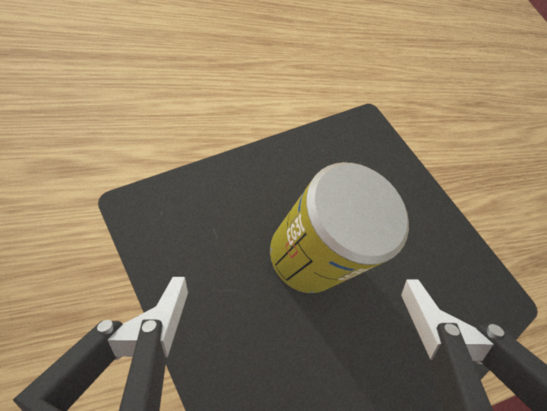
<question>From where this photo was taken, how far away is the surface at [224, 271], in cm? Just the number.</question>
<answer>26.8</answer>
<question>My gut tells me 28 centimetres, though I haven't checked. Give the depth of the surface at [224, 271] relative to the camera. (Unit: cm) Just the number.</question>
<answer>26.8</answer>
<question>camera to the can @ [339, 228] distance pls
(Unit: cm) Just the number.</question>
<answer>18.6</answer>
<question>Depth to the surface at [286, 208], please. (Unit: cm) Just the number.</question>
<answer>31</answer>
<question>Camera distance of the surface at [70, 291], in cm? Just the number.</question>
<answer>23.3</answer>
